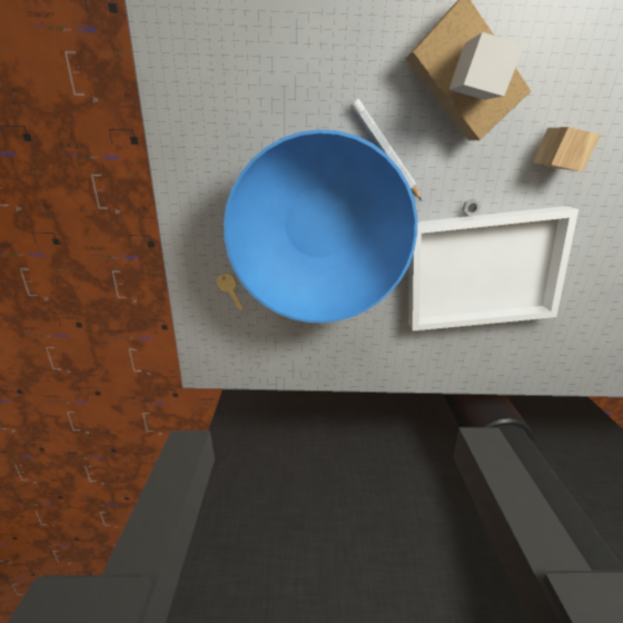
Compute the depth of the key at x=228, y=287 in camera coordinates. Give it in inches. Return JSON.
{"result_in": 17.9}
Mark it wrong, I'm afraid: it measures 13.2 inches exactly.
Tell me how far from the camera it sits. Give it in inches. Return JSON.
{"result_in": 13.2}
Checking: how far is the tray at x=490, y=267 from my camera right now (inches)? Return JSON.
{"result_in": 12.9}
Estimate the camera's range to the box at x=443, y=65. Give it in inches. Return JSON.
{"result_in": 9.7}
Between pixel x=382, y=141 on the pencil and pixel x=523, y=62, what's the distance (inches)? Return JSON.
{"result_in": 4.4}
